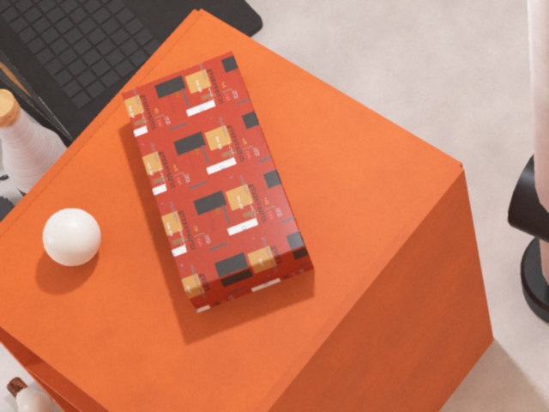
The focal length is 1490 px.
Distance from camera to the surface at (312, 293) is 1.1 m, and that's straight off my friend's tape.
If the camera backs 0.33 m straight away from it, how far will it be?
1.43 m
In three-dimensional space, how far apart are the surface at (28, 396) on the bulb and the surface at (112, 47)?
0.417 m
